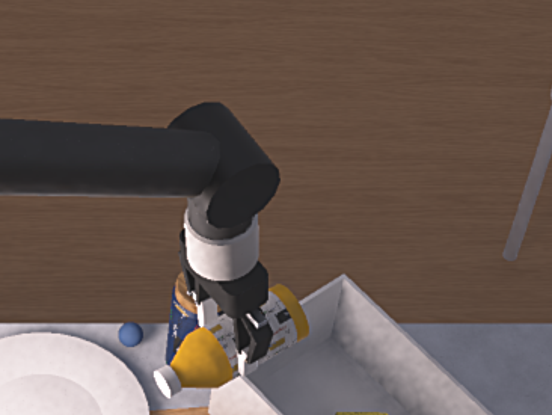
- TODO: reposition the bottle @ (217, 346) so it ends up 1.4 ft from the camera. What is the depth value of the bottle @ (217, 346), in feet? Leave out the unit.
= 5.9
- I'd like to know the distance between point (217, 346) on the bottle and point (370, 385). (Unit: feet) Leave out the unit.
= 1.5
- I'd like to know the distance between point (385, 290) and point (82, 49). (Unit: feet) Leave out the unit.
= 2.8
